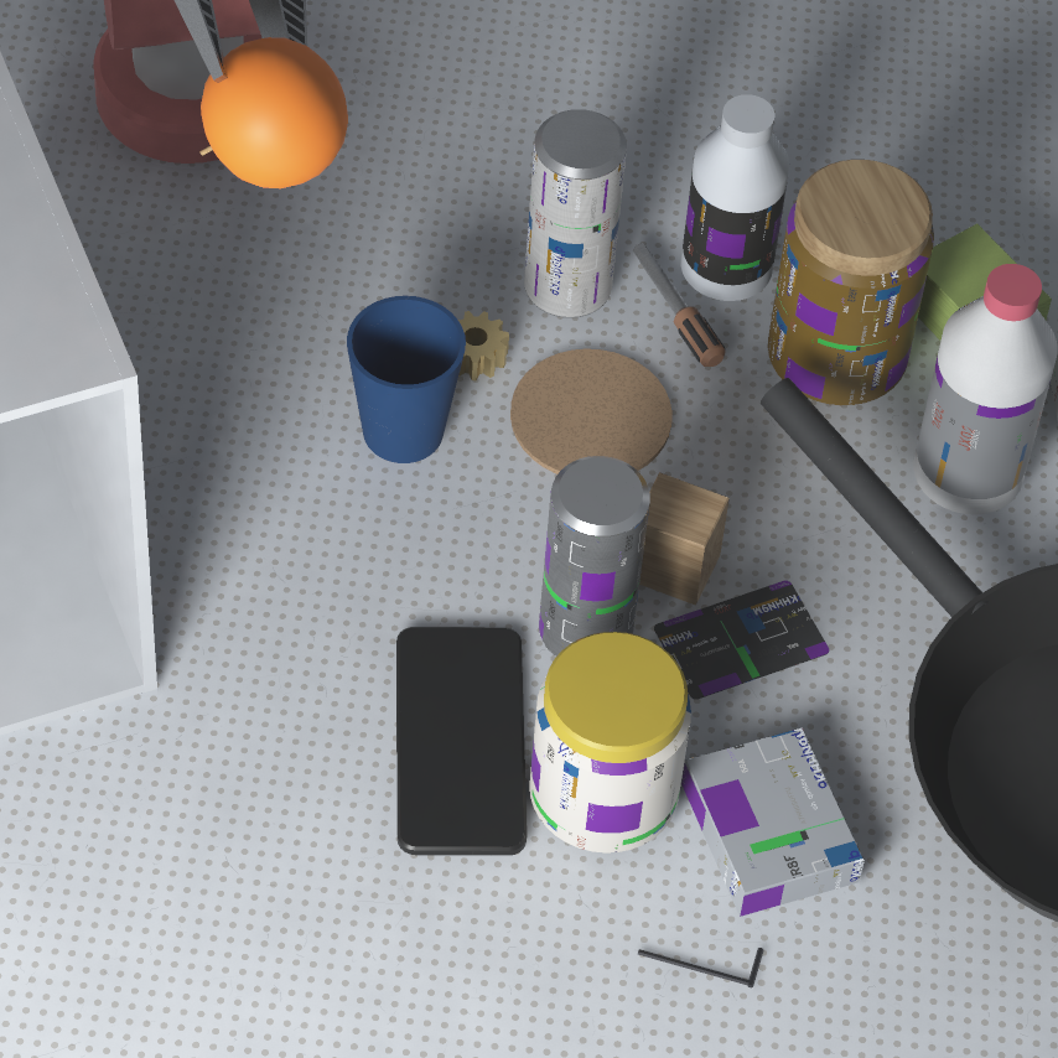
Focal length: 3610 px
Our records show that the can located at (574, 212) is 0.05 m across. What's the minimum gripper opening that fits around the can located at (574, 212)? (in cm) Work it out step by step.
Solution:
Physical span ~ 5.0 cm (as stated)
There's nothing to calculate: the width is 5.0 cm.
